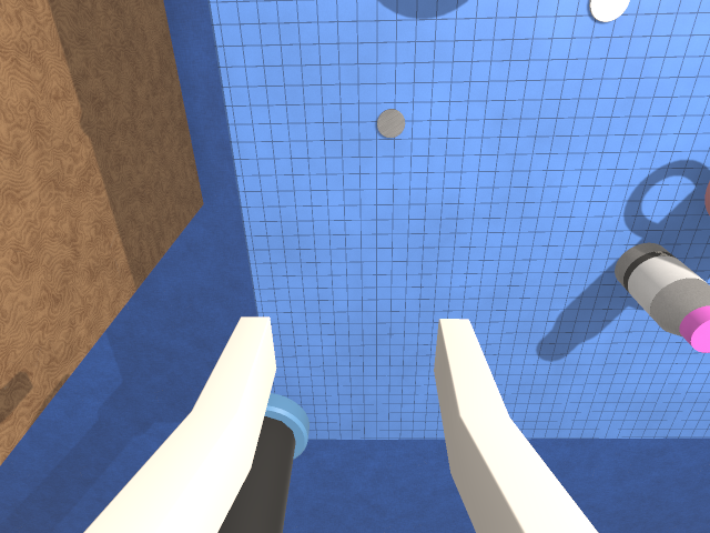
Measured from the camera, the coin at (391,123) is 33.3 centimeters away.
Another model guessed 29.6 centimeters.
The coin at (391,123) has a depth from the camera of 33.3 centimeters.
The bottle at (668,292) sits 33.1 centimeters from the camera.
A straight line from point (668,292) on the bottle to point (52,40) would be 72.9 centimeters long.
